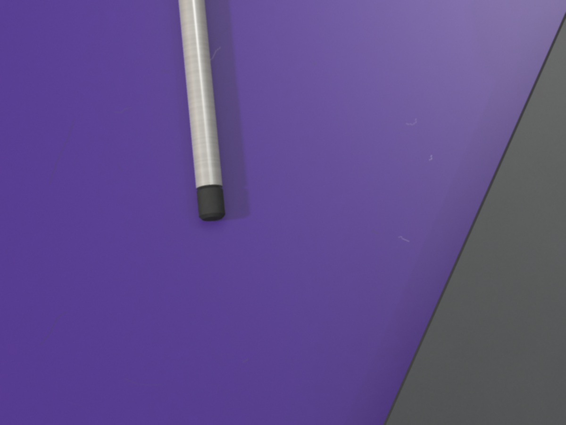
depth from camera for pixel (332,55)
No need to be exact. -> roughly 79 cm
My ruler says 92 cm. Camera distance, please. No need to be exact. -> 92 cm
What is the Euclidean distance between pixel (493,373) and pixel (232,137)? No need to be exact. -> roughly 14 cm
